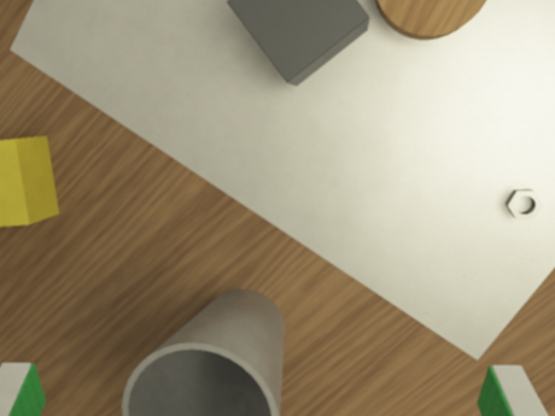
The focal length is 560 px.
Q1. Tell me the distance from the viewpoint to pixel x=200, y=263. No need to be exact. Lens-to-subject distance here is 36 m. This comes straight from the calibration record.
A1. It looks closer to 36 cm, so I'd double-check that 36 m.

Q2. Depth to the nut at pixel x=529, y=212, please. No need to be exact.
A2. 32 cm.

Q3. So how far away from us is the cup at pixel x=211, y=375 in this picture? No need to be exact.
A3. 34 cm.

